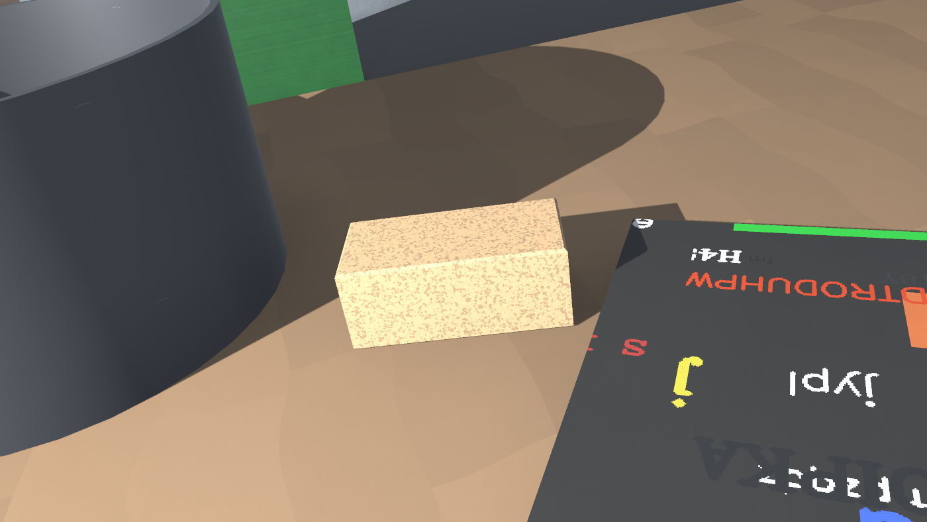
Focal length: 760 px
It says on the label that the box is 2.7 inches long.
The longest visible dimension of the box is 2.7 inches.
